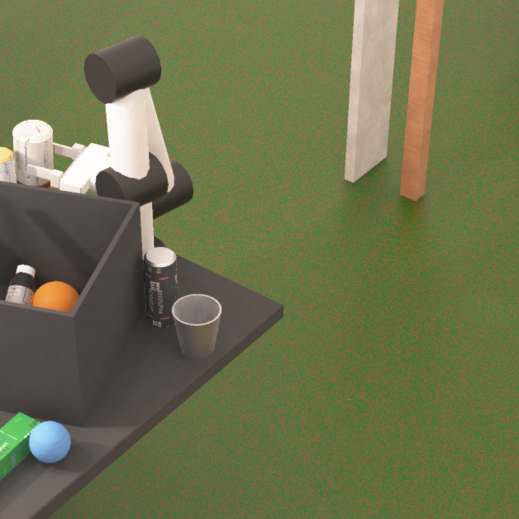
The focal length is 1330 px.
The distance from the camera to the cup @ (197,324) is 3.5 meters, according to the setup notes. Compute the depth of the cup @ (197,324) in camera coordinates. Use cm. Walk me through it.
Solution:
Depth ≈ 350.0 cm, as given
There's nothing to calculate: the depth is 350.0 cm.
